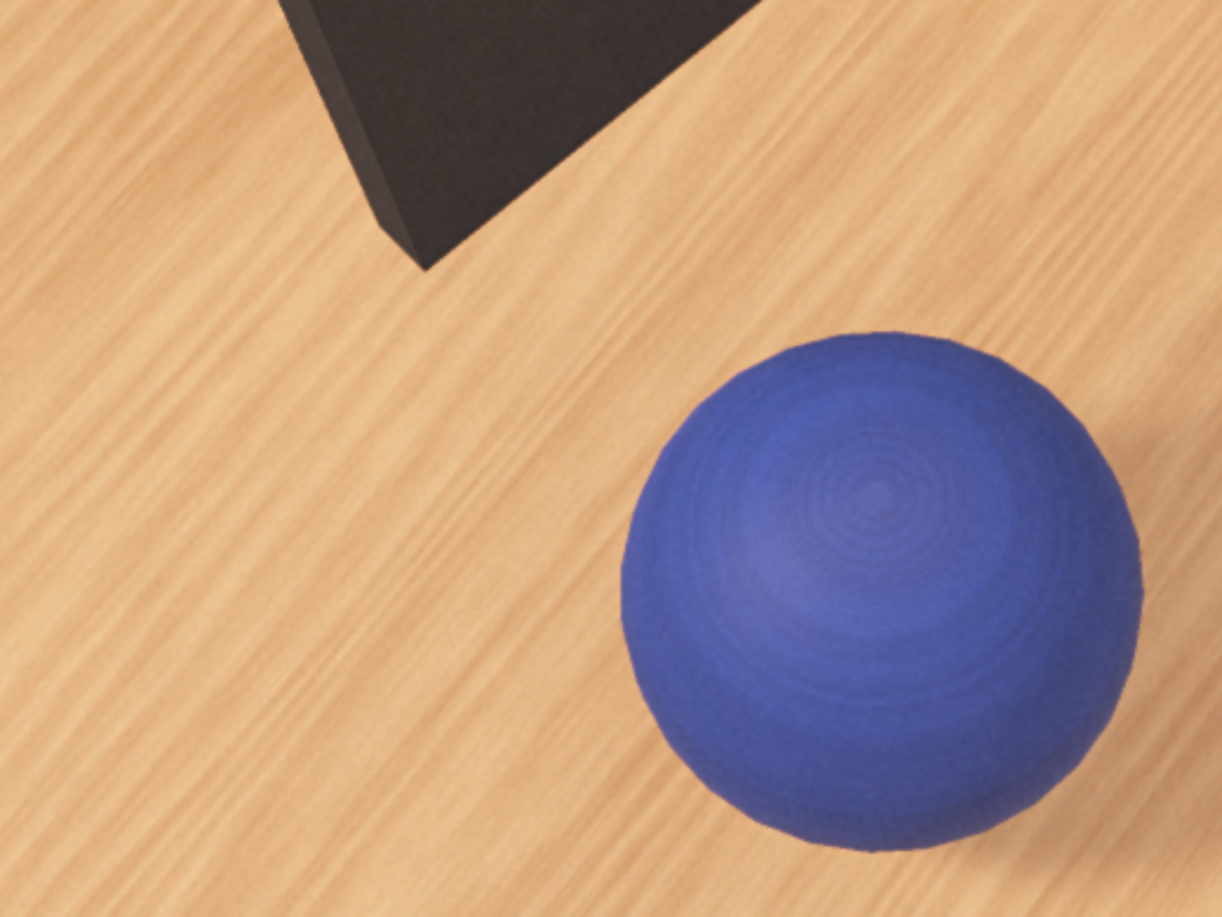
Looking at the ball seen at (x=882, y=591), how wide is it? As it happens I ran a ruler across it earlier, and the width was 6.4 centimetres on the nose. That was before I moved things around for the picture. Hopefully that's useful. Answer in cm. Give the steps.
True span ≈ 6.4 cm, as given
No estimate is needed, so the answer is 6.4 cm.
